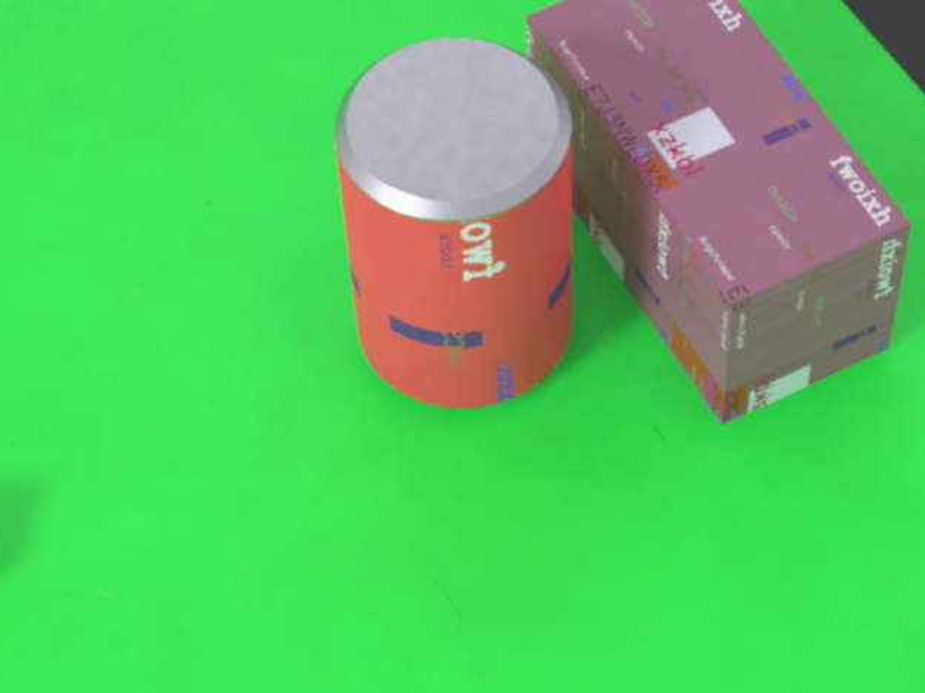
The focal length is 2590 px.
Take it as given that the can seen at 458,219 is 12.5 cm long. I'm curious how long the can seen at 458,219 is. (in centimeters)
12.5 cm
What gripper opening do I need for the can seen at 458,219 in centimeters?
7.2 cm
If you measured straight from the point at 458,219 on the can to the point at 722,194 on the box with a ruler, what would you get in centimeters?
9.9 cm
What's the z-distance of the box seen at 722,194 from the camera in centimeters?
83.6 cm
